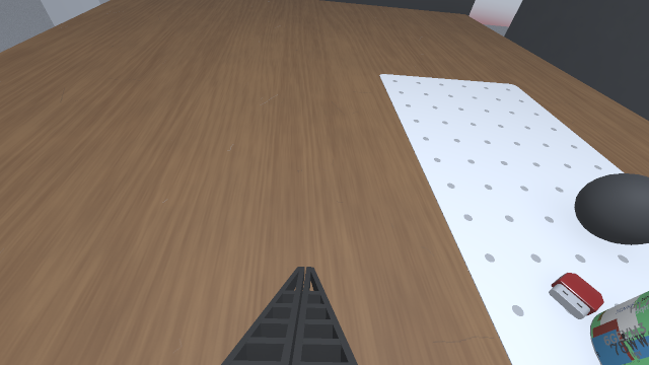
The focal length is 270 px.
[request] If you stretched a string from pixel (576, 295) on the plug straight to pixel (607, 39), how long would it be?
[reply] Estimated: 767 mm.
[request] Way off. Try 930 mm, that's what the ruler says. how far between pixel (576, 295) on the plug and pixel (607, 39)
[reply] That's given as 930 mm.
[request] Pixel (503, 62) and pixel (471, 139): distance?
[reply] 419 mm
